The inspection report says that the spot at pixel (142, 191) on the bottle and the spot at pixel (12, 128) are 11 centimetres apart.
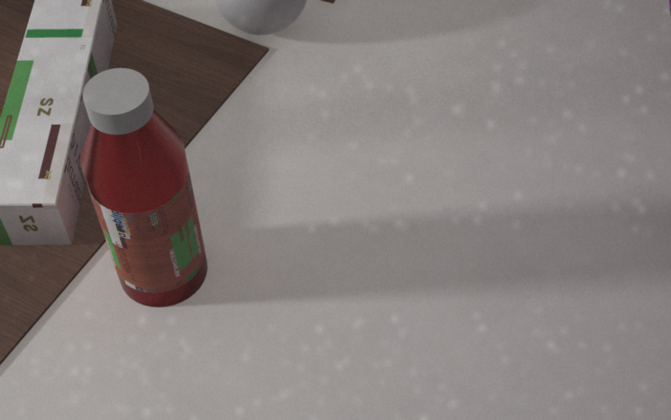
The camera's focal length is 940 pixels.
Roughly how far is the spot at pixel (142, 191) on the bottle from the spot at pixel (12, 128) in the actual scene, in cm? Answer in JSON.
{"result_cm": 11}
